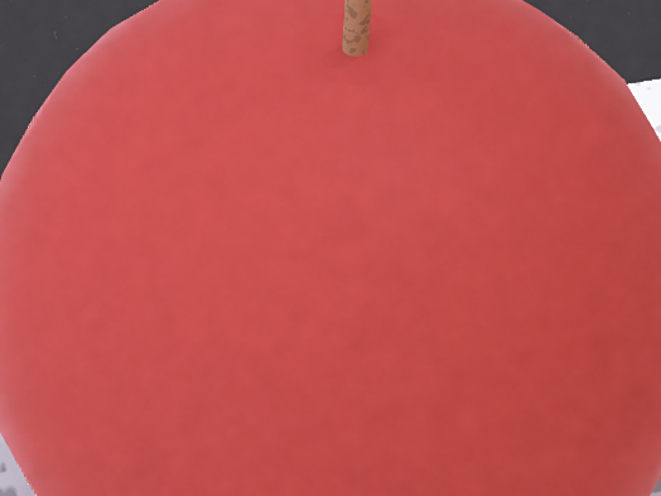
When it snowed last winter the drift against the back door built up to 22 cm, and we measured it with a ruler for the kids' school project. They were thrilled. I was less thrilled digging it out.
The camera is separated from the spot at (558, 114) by 19 cm.
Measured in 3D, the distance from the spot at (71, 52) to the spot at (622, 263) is 54 cm.
